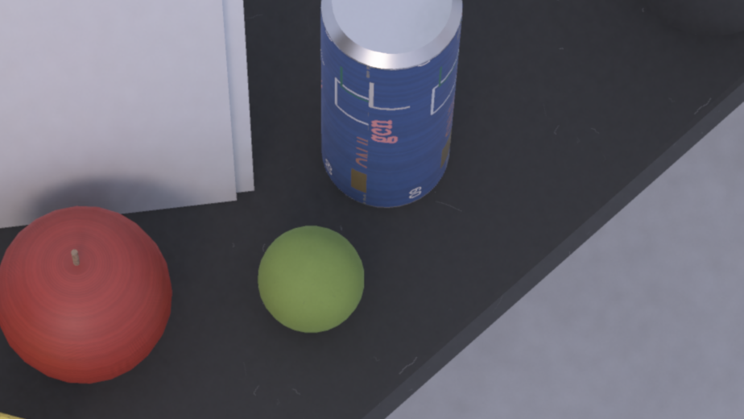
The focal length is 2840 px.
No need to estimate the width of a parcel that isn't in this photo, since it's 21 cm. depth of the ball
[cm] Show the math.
Actual size ~ 4.2 cm
Edge pixels: (258, 279), (363, 279)
Size in the image = 363 - 258 = 105 px
Distance = focal length * actual size / size in the image = 2840 * 4.2 / 105 = 113.6 cm
